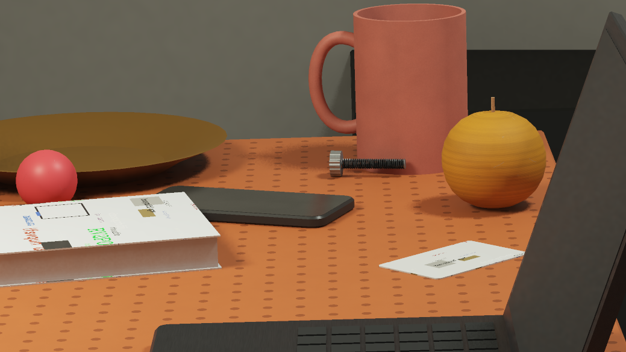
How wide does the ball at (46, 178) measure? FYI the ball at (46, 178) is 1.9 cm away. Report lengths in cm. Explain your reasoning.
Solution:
1.9 cm can't be right, so I'll go by the picture.
Depth ≈ 193.6 cm
Endpoints: (15, 178), (76, 173)
Size in the image = √((76 - 15)² + (178 - 173)²) = 61 px
Focal length ≈ 2790 px
Real size = depth · size in the image / focal length = 193.6 · 61 / 2790 = 4.2 cm
